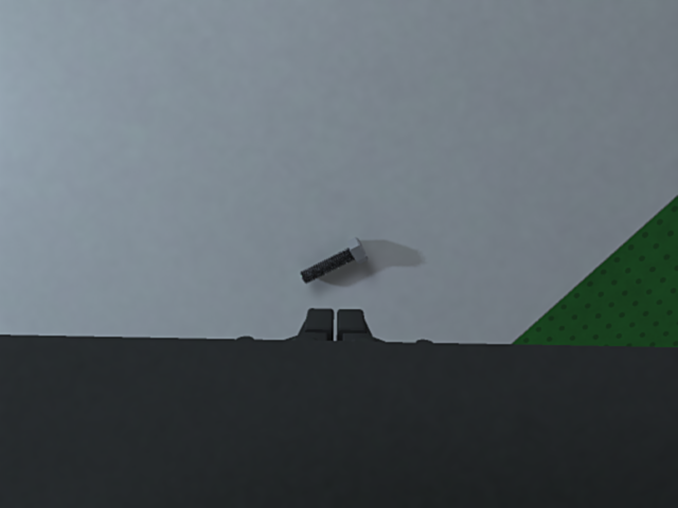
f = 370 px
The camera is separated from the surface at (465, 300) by 21.1 cm.
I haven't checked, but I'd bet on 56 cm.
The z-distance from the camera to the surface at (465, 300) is 21.1 cm.
